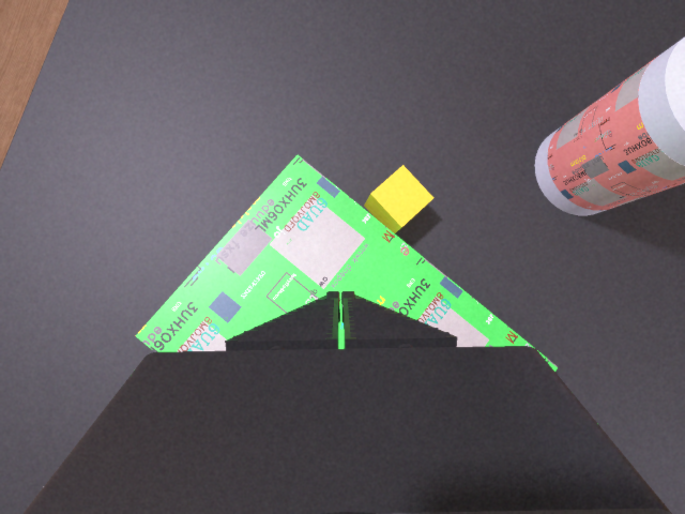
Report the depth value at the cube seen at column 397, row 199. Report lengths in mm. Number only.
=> 249
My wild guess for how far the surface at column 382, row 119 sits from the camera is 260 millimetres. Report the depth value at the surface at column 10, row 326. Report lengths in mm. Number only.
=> 243
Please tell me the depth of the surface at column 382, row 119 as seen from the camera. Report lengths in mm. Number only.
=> 284
